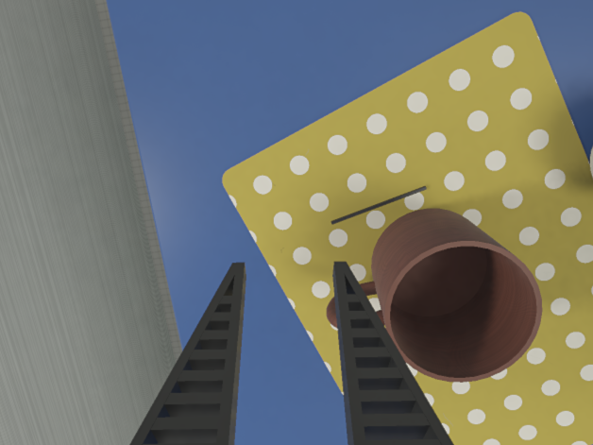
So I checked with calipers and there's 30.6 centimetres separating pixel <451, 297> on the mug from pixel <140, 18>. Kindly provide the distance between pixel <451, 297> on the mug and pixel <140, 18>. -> 30.6 centimetres.
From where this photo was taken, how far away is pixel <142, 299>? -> 103.8 centimetres.
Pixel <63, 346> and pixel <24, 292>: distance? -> 12.8 centimetres.
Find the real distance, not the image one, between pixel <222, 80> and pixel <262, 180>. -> 7.7 centimetres.
